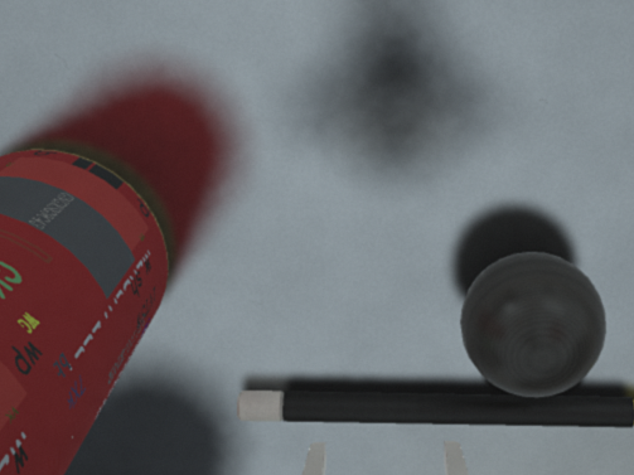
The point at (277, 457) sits 289 millimeters from the camera.
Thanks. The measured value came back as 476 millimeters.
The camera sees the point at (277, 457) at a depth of 476 millimeters.
